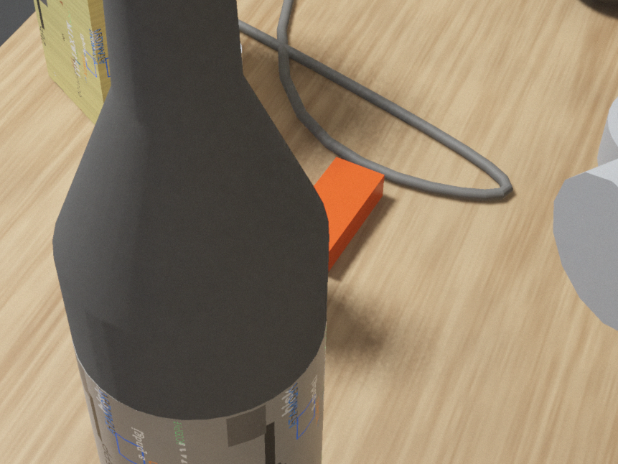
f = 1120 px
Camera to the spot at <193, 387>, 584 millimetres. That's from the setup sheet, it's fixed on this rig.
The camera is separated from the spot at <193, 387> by 584 millimetres.
